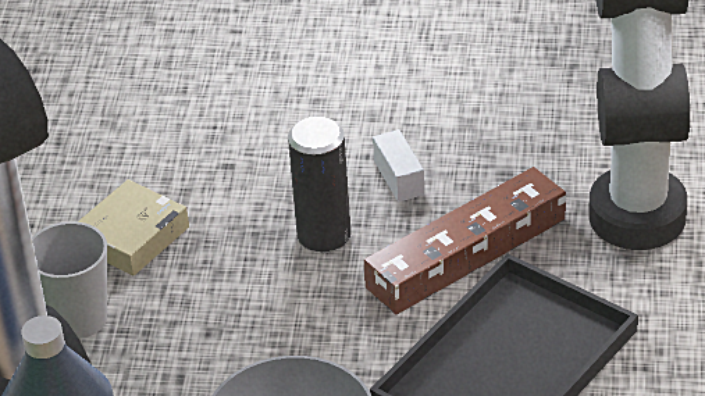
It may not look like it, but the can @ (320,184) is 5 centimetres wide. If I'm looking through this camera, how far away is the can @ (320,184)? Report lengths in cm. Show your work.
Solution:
Physical span ≈ 5.0 cm (your figure)
Edges: (293, 186), (347, 182)
Span in pixels = √((347 − 293)² + (186 − 182)²) = 54 px
Focal length ≈ 2290 px
Distance = focal length × physical span / span in pixels = 2290 × 5.0 / 54 = 212.0 cm
